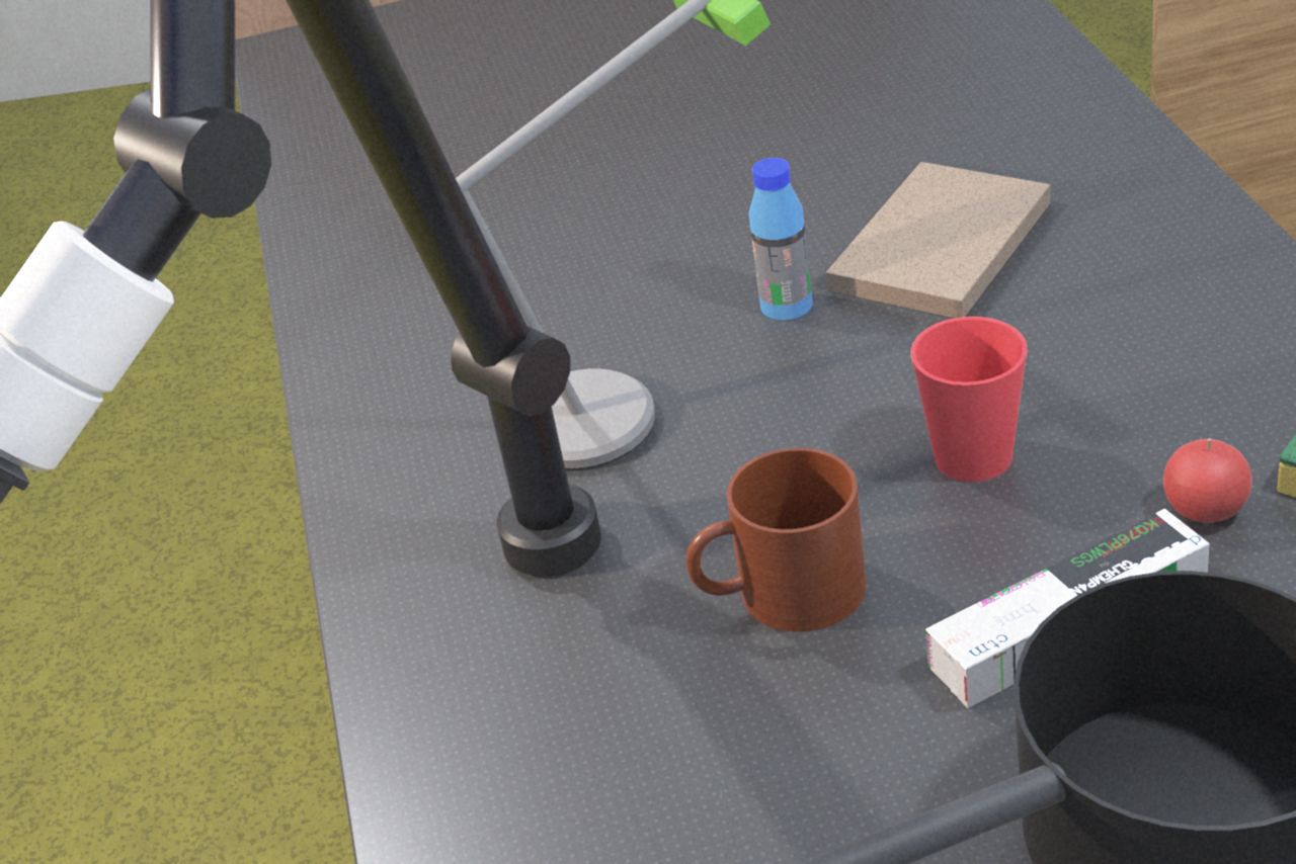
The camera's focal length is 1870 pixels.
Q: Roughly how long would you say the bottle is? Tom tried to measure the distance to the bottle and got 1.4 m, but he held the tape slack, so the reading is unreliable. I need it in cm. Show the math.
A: Distance from the camera ≈ 156.4 cm
Opposite edges: (769, 159), (788, 319)
Apparent span = √((788 − 769)² + (319 − 159)²) = 161 px
Physical span = distance from the camera × apparent span / focal length = 156.4 × 161 / 1870 = 13.5 cm
